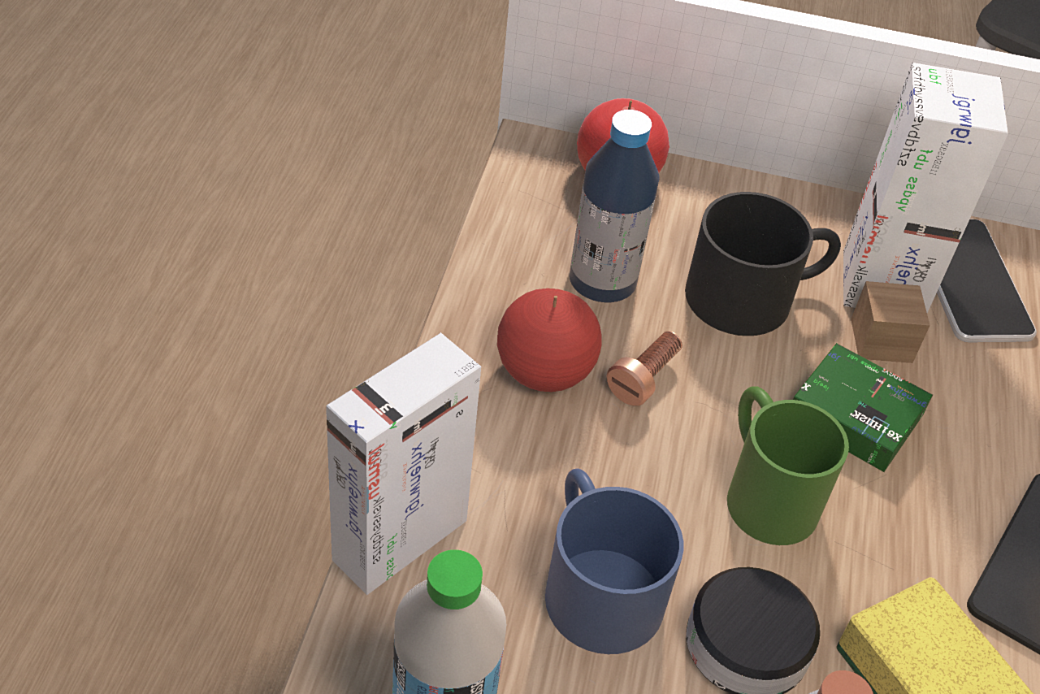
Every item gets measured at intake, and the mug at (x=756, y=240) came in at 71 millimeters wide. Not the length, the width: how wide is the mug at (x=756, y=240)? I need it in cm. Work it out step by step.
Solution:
Actual size = 7.1 cm (as stated)
No estimate is needed, so the answer is 7.1 cm.
